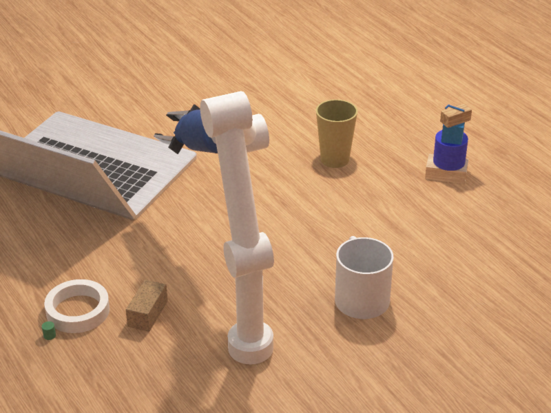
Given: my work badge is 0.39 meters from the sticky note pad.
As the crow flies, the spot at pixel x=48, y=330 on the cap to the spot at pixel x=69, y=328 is 0.04 meters.
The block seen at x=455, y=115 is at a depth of 1.99 meters.
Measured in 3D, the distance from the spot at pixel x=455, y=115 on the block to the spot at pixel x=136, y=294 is 0.66 meters.
